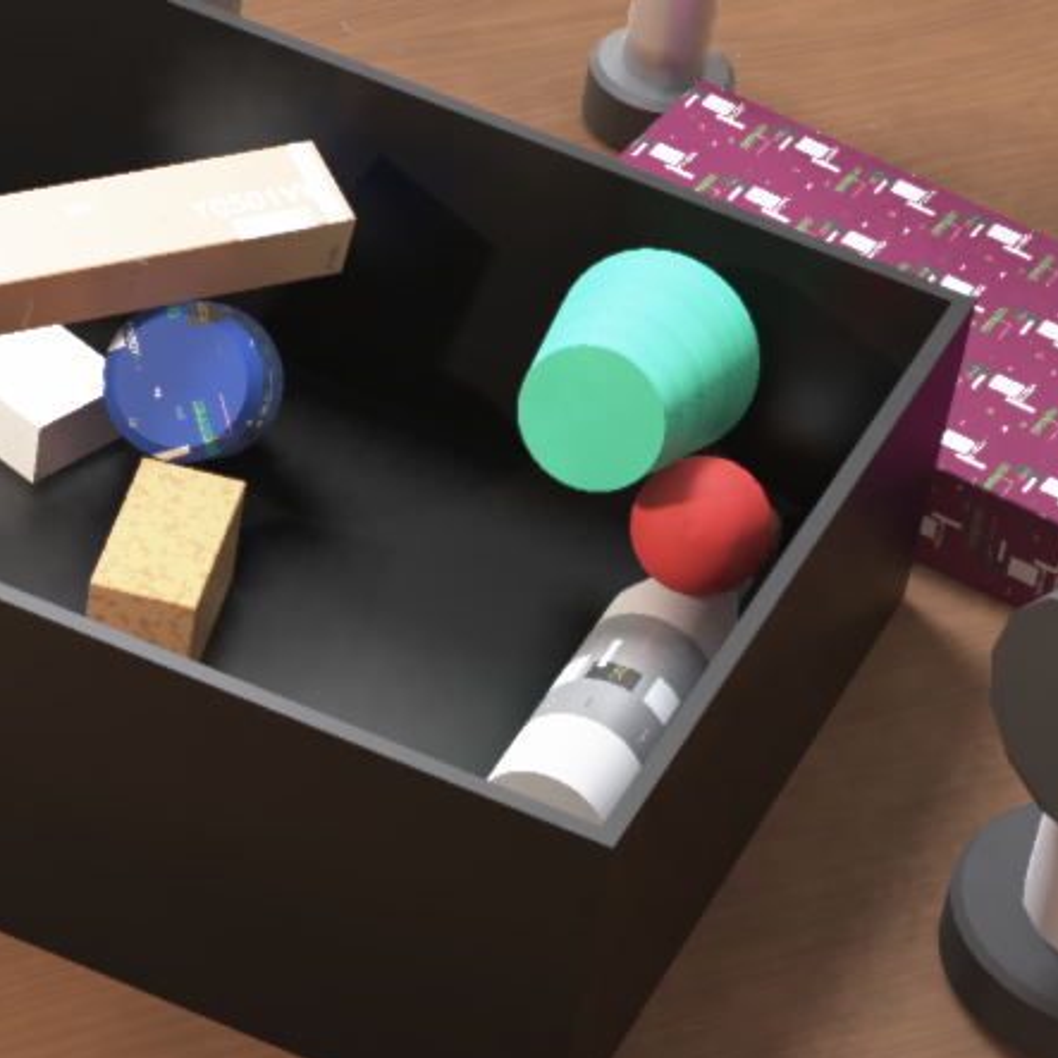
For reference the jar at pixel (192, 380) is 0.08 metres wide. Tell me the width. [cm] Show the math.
Actual size = 8.0 cm (from the question)
There's nothing to calculate: the width is 8.0 cm.
